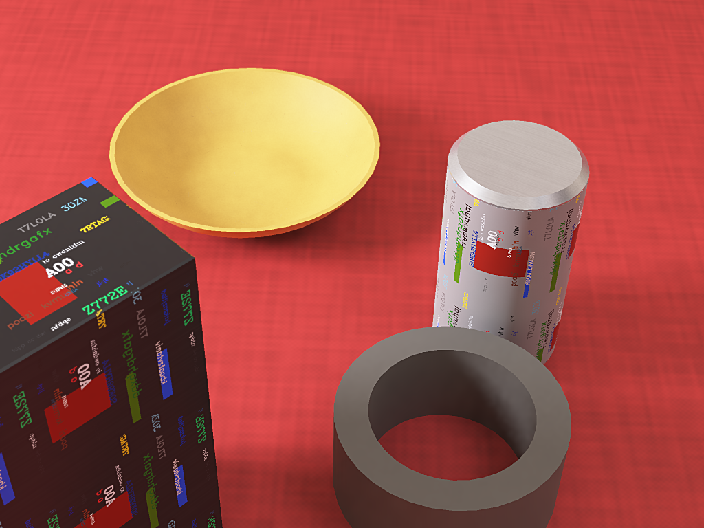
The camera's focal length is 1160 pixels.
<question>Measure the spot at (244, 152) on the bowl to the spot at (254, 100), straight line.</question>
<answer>0.039 m.</answer>
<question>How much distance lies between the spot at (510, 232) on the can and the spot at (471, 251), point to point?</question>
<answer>0.025 m.</answer>
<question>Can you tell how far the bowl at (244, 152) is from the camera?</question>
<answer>0.733 m.</answer>
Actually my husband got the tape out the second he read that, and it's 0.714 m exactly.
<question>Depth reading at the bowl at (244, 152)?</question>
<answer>0.714 m.</answer>
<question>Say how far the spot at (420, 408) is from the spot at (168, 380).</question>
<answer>0.172 m.</answer>
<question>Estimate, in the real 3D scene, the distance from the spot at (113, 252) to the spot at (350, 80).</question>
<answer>0.404 m.</answer>
